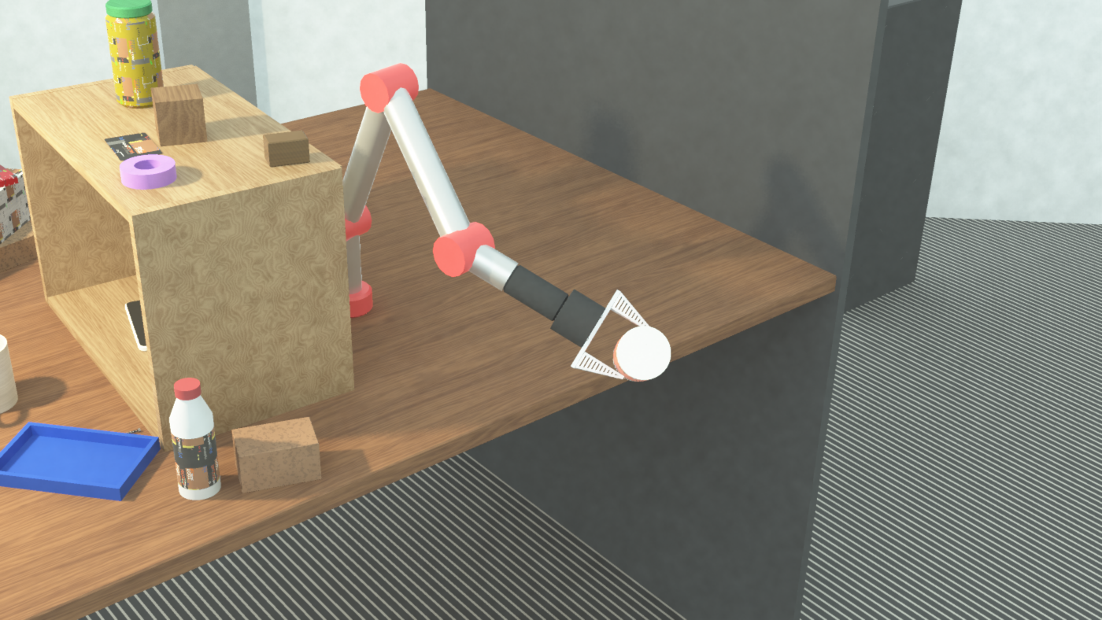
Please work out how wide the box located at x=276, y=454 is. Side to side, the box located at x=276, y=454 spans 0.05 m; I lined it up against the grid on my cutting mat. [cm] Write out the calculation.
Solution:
True size = 5.0 cm (as stated)
Answer: 5.0 cm
